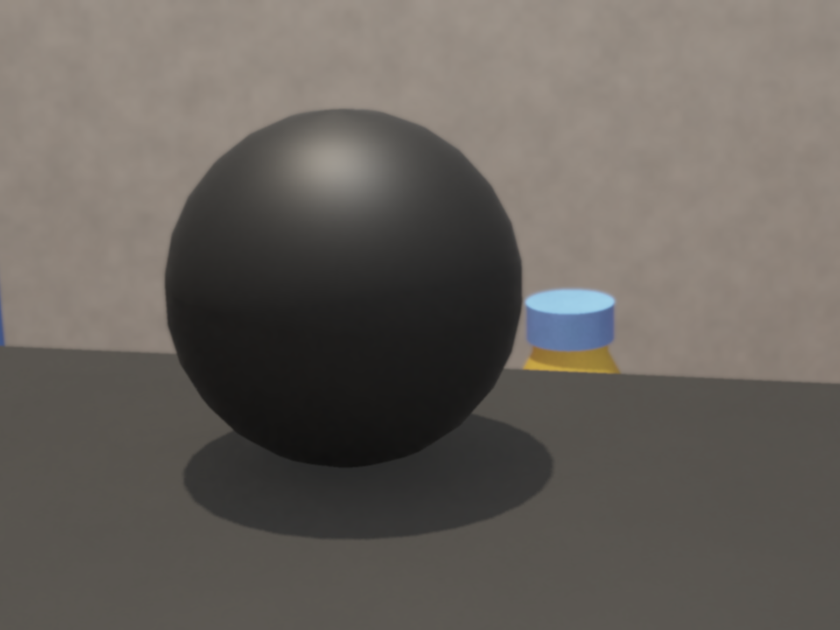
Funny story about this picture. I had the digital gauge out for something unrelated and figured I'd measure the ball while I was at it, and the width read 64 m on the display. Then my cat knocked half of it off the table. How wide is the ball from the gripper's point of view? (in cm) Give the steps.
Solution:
64 m can't be right, so I'll go by the picture.
Depth ~ 32.5 cm
Edge pixels: (164, 287), (521, 287)
Apparent size = 521 - 164 = 357 px
Focal length ~ 1810 px
True size = depth * apparent size / focal length = 32.5 * 357 / 1810 = 6.4 cm
